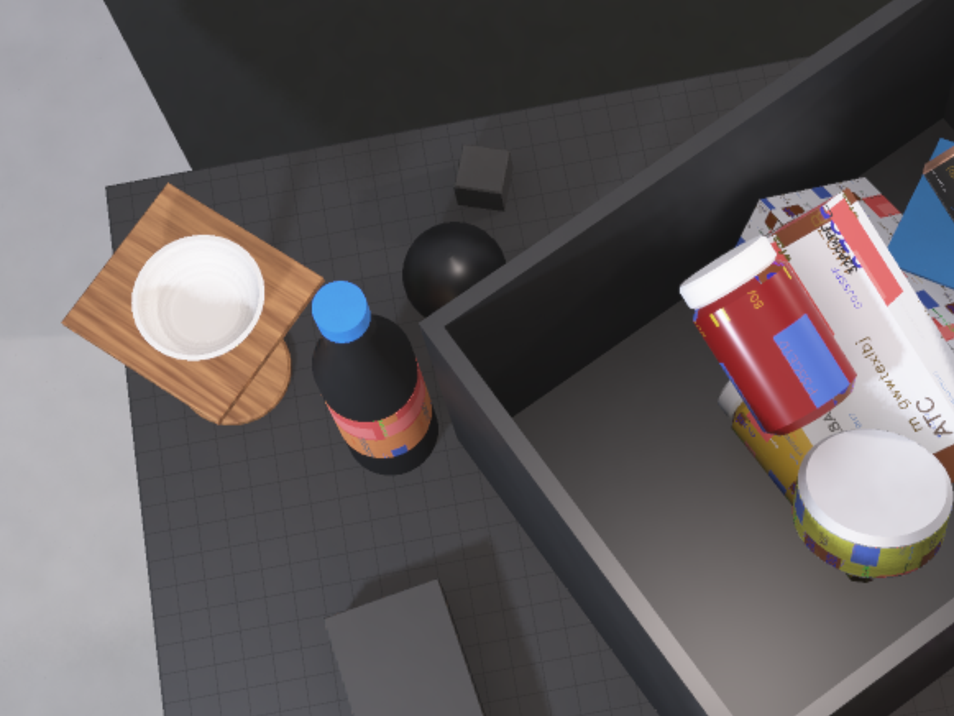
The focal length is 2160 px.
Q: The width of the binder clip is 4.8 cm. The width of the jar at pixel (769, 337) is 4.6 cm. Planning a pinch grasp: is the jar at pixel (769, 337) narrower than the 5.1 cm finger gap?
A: yes
